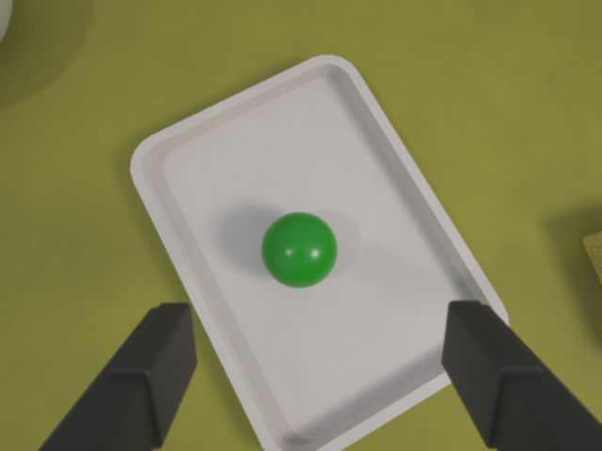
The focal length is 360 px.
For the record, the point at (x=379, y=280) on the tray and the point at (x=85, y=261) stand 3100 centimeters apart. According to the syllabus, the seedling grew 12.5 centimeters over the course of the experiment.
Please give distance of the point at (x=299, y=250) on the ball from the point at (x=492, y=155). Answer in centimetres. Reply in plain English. Straight line: 18.1 centimeters.
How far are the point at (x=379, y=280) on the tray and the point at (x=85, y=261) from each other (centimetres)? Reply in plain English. That 3100 centimeters doesn't fit this picture. I'd estimate 21.5 centimeters.
